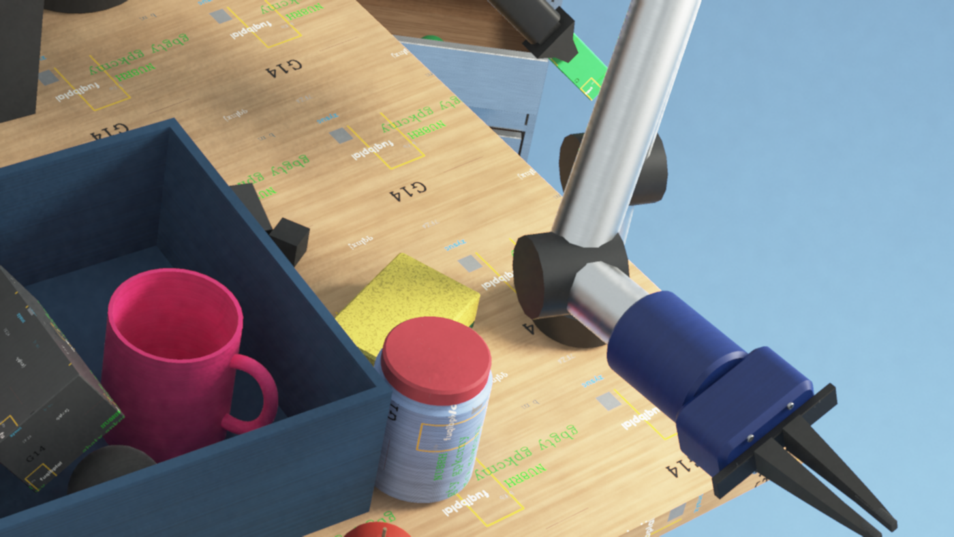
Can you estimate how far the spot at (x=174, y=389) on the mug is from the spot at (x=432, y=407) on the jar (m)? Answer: About 0.17 m, straight-line.
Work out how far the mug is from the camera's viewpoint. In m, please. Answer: I'd say 2.07 m.
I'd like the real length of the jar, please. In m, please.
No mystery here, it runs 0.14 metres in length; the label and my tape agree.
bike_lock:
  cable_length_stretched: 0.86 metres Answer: According to the information above, 0.14 m.
